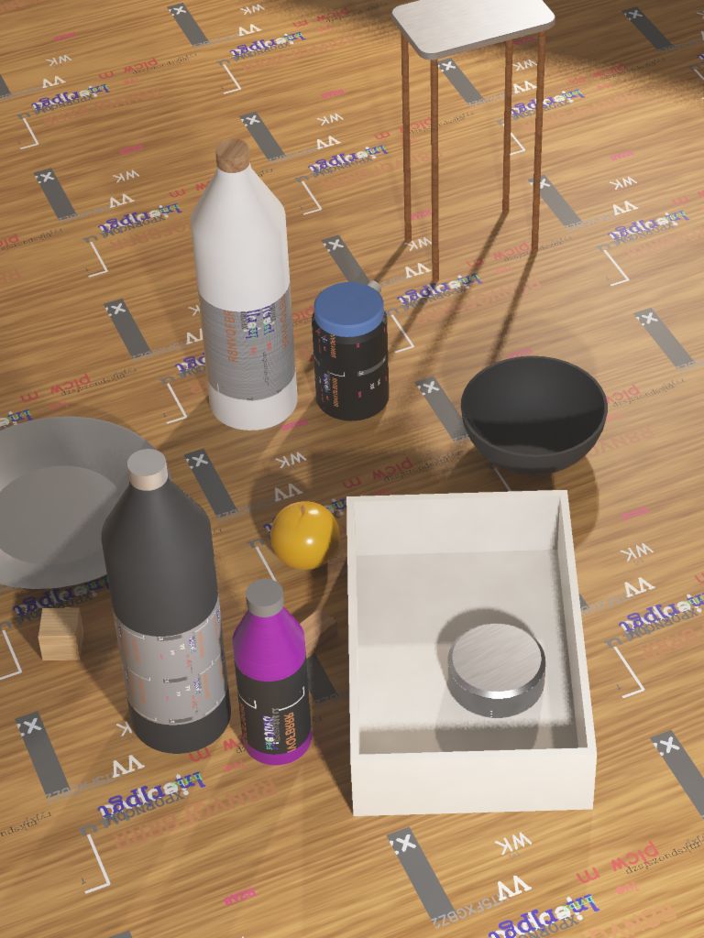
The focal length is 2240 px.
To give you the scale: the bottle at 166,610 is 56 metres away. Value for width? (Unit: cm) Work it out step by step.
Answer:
56 metres can't be right, so I'll go by the picture.
Depth ~ 182.2 cm
Edges: (112, 607), (217, 595)
Apparent size = sqrt((217 - 112)**2 + (607 - 595)**2) = 106 px
Physical size = depth * apparent size / focal length = 182.2 * 106 / 2240 = 8.6 cm
